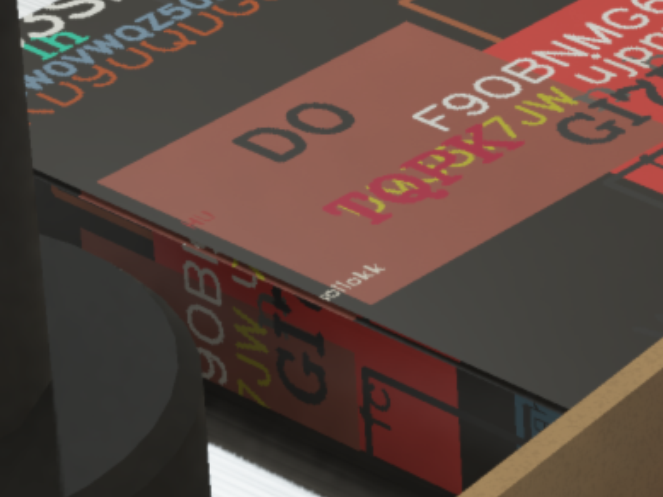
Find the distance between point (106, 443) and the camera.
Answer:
Relative to the camera, point (106, 443) sits at a depth of 35.4 inches.
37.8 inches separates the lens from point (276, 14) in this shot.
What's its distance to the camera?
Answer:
Point (276, 14) sits 37.8 inches from the camera.
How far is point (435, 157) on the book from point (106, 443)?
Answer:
Taking depth into account, point (435, 157) on the book and point (106, 443) are 4.3 inches apart.
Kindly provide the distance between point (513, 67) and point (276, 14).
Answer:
Point (513, 67) and point (276, 14) are 1.9 inches apart.
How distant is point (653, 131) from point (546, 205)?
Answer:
In the real scene, point (546, 205) and point (653, 131) are separated by 1.2 inches, point to point.
